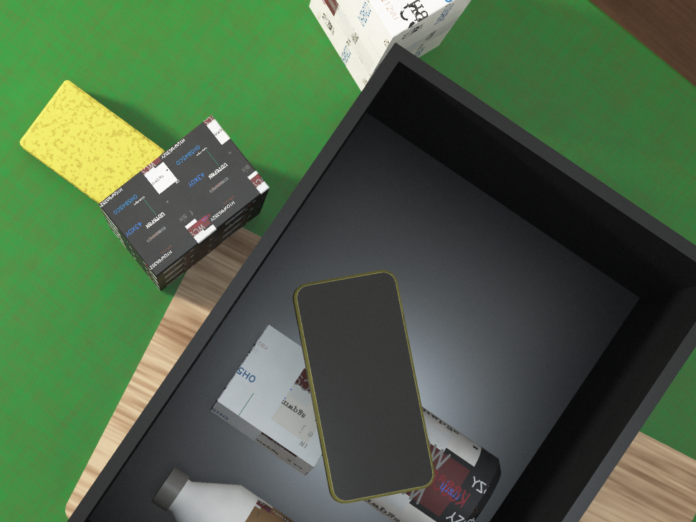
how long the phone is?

0.15 metres

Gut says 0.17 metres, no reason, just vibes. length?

0.15 metres

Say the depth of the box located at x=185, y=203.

1.21 metres

